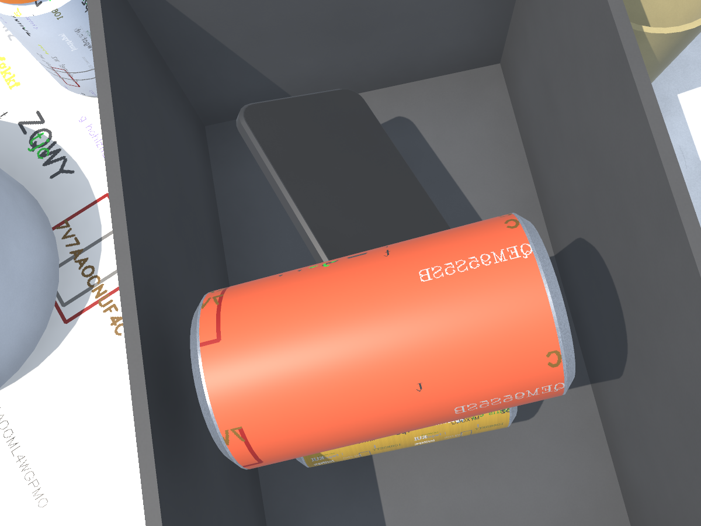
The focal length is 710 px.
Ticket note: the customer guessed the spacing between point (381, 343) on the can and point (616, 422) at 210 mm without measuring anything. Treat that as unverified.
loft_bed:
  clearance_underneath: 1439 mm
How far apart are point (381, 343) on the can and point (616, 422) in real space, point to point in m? It comes to 0.193 meters.
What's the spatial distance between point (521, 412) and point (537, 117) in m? Looks like 0.162 meters.
